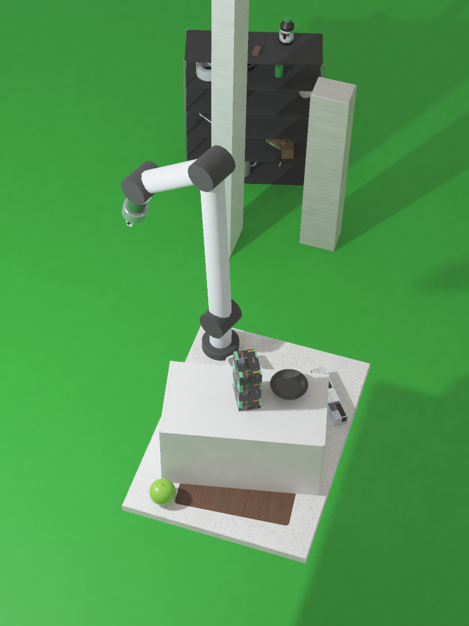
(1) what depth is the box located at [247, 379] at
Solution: 390 cm
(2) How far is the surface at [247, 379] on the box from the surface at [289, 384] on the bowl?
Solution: 22 cm
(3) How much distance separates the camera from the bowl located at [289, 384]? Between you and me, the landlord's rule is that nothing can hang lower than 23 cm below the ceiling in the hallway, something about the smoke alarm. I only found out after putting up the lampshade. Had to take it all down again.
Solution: 407 cm
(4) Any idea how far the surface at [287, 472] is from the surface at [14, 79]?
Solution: 309 cm
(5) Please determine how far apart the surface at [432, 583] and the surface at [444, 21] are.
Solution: 312 cm
